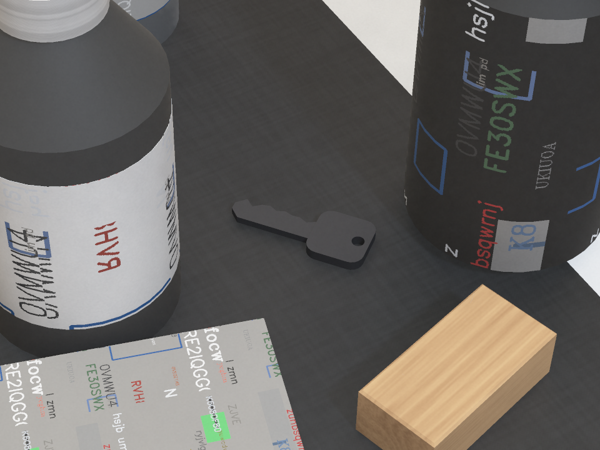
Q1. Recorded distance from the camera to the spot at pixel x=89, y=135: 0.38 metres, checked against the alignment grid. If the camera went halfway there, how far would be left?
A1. 0.19 metres

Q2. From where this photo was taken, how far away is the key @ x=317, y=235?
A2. 0.465 metres

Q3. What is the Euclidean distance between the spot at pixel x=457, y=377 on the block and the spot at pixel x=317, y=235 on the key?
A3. 0.072 metres

